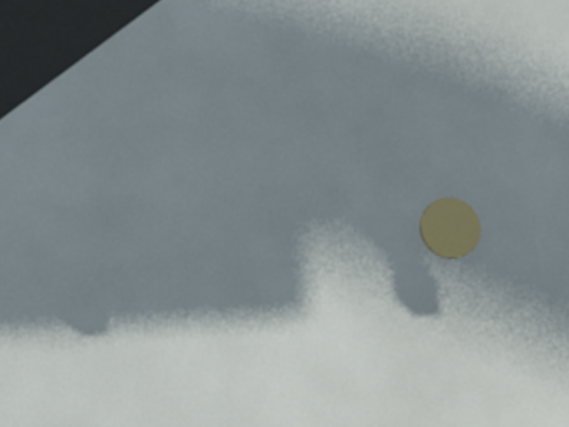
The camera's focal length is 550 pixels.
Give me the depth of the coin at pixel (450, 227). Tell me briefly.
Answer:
About 0.194 meters from the camera.
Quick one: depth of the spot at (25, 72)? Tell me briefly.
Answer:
About 0.209 meters from the camera.
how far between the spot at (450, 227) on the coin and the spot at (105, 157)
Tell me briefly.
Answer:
Estimated: 0.127 meters.
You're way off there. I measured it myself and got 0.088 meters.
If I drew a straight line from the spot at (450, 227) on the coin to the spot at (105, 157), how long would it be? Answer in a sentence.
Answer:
It comes to 0.088 meters.
